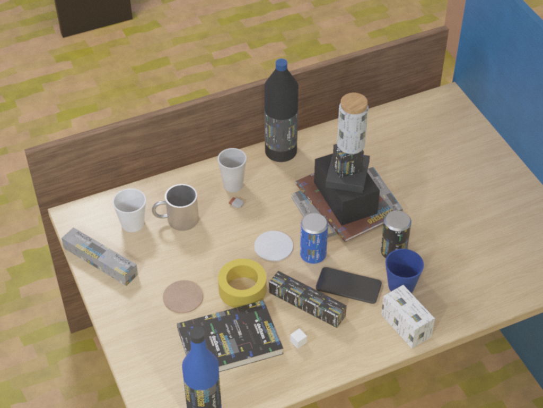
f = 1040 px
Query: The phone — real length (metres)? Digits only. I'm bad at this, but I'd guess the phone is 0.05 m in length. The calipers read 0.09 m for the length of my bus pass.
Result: 0.15
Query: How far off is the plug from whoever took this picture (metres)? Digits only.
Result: 2.69
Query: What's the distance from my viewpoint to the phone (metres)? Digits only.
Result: 2.51
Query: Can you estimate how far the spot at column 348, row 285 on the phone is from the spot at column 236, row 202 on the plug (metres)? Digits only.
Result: 0.38
